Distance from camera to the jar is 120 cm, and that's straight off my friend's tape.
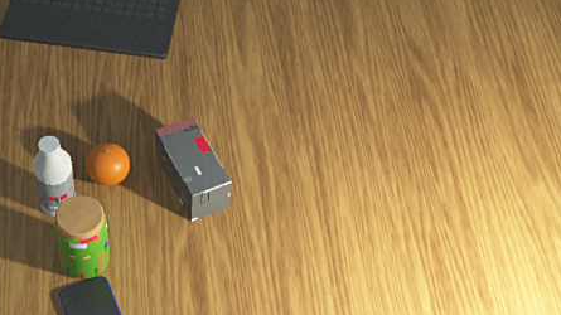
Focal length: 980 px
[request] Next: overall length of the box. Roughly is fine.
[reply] 13 cm
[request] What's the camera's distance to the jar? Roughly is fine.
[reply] 120 cm
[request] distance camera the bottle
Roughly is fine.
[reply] 127 cm
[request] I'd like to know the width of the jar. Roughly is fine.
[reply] 6 cm
